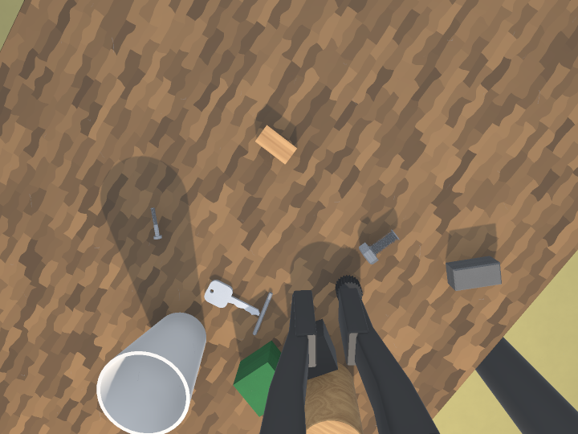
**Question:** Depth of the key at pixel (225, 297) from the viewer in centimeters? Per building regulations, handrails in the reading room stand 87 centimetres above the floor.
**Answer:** I'd say 39 centimetres.

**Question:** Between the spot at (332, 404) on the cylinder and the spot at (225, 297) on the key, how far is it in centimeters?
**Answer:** I get 13.8 centimetres.

